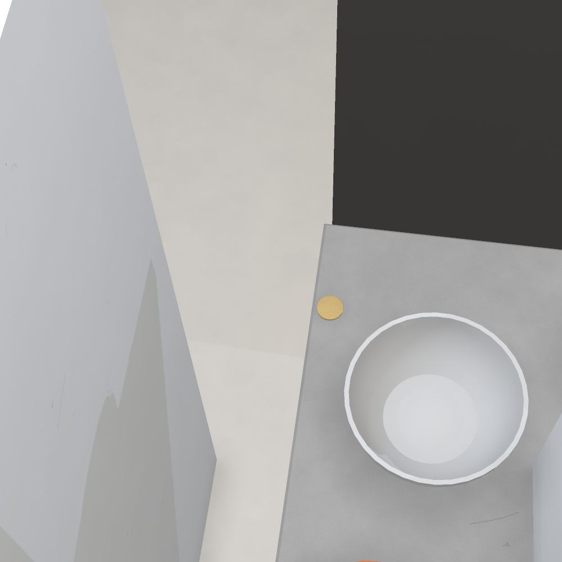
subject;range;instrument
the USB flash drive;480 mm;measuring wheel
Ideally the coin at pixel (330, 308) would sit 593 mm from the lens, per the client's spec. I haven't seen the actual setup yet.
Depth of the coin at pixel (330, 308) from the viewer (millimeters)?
815 mm
